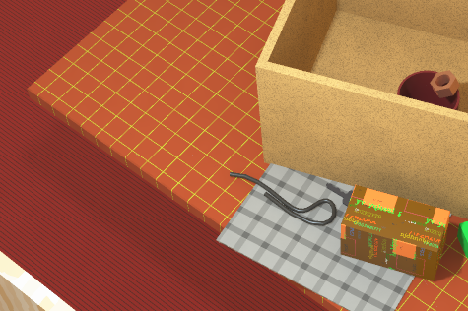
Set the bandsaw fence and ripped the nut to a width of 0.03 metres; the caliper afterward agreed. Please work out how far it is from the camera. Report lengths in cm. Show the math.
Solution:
Real span = 3.0 cm (from the question)
Endpoints: (434, 89), (455, 78)
Span in the image = √((455 − 434)² + (89 − 78)²) = 24 px
Focal length ≈ 1190 px
Distance from the camera = focal length × real span / span in the image = 1190 × 3.0 / 24 = 148.8 cm
